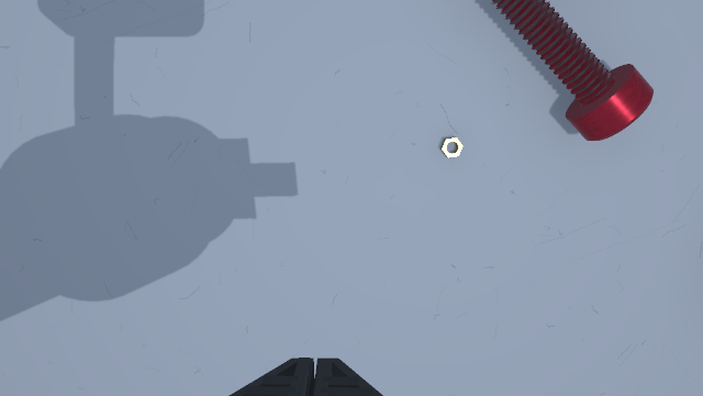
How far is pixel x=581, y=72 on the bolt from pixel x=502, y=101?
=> ~4.1 cm
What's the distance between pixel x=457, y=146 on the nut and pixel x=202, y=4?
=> ~14.5 cm
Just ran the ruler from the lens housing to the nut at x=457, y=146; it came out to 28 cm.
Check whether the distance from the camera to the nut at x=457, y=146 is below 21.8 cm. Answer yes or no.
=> No
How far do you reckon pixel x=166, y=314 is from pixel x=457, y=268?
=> ~14.7 cm
